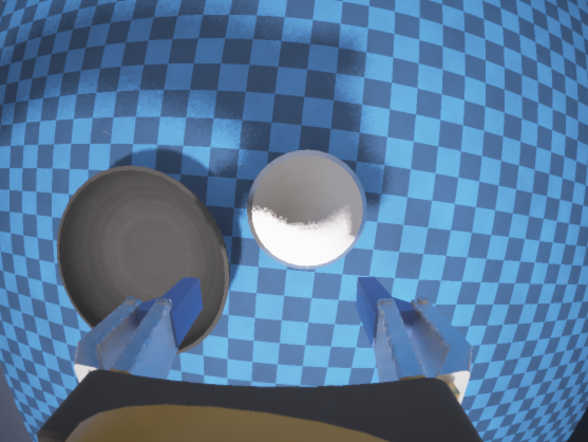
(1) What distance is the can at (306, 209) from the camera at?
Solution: About 21.8 centimetres
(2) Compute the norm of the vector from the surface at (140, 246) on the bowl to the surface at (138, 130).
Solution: About 9.9 centimetres
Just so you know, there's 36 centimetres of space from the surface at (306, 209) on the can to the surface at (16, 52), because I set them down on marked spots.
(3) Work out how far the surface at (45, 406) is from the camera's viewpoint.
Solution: About 28.4 centimetres
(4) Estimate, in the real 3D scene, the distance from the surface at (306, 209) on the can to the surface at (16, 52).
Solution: 36 centimetres
